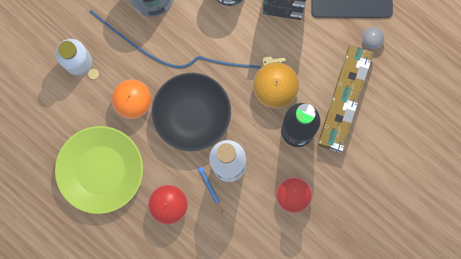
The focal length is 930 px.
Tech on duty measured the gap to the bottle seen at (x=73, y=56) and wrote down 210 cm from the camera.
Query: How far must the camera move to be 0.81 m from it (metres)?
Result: 1.29 m
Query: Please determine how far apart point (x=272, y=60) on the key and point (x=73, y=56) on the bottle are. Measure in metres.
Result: 0.47 m
